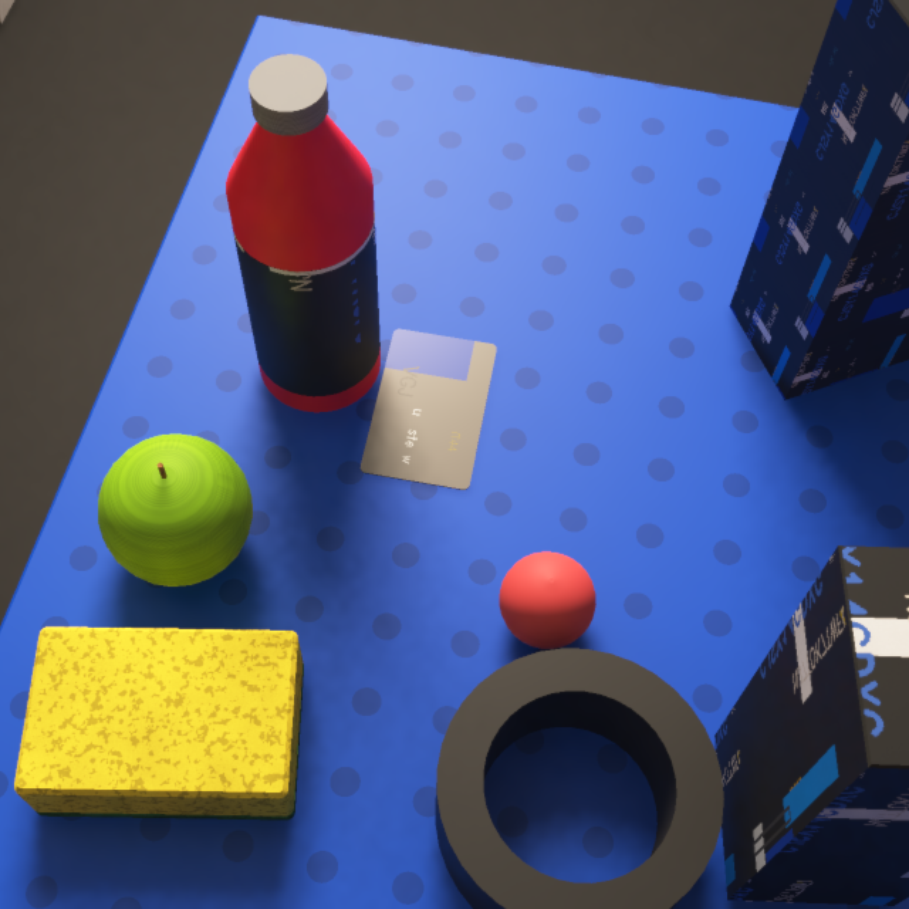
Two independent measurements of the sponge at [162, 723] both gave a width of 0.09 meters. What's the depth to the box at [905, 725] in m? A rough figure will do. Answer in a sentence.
The camera is 0.44 meters from the box at [905, 725].

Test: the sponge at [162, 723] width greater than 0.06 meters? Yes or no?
yes

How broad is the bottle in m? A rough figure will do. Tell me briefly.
0.07 meters wide.

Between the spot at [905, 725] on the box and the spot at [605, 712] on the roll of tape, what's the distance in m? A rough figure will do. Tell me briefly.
Straight line: 0.22 meters.

